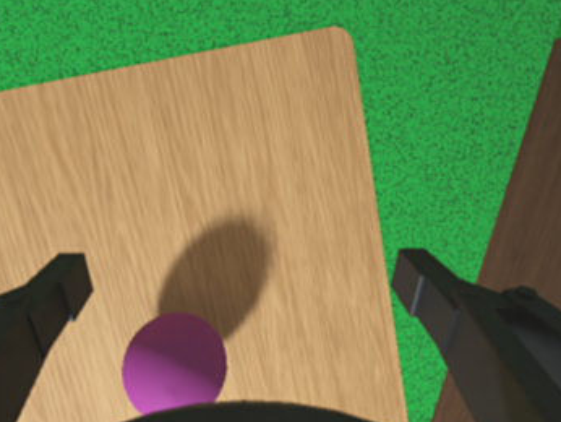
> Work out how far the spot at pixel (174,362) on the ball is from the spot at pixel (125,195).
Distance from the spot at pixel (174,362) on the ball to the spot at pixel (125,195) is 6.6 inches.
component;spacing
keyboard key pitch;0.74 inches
6.6 inches
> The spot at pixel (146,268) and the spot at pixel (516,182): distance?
76 inches
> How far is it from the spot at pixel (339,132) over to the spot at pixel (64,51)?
10.9 inches
